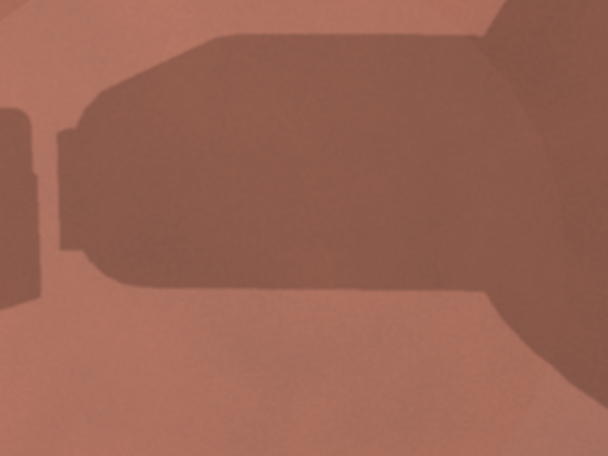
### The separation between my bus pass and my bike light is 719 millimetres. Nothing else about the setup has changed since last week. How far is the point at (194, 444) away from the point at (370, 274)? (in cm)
3.9cm

